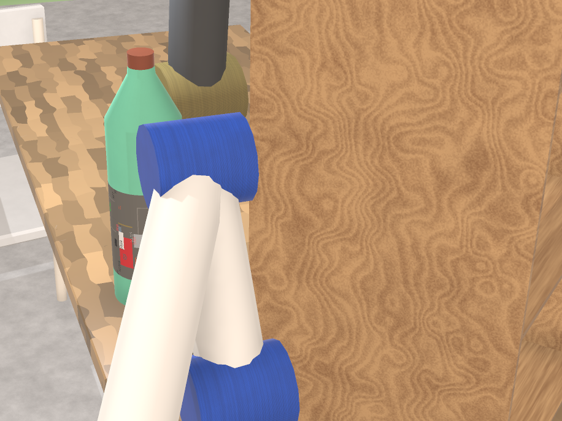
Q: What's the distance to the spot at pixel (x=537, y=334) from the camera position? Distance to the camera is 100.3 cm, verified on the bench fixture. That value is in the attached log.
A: The spot at pixel (x=537, y=334) is at a depth of 100.3 cm.
